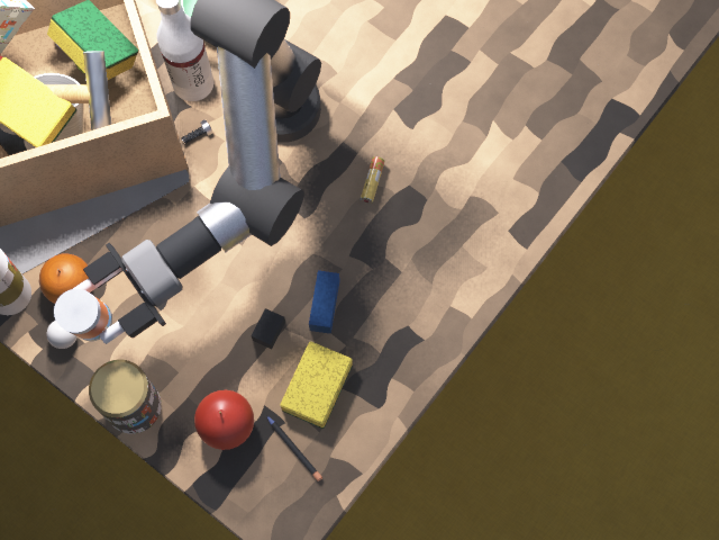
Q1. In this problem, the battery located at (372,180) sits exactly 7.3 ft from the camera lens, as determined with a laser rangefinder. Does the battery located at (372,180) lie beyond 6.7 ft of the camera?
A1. yes

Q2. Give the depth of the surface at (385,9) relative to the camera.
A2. In camera coordinates, the surface at (385,9) has a depth of 7.8 ft.

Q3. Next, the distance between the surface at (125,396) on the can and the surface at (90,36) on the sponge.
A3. The 3D distance between the surface at (125,396) on the can and the surface at (90,36) on the sponge comes to 2.2 ft.

